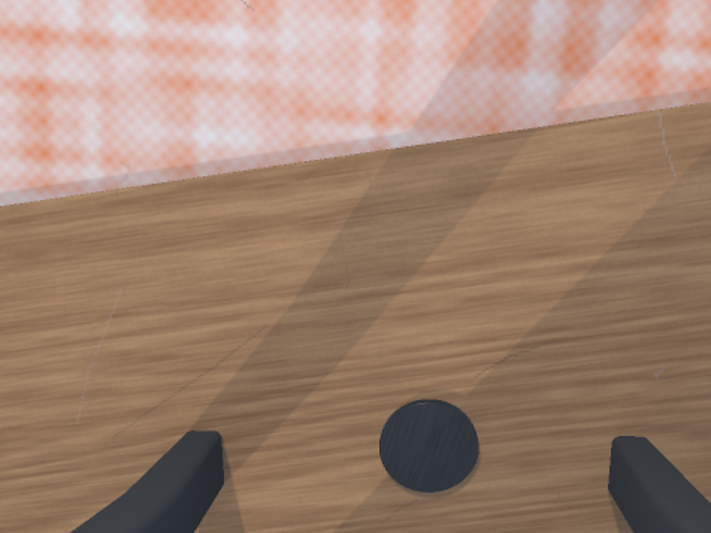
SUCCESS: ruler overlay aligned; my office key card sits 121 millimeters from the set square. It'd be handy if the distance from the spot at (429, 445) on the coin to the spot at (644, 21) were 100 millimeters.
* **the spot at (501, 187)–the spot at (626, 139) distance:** 23 millimeters.
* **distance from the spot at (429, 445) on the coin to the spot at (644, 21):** 87 millimeters.
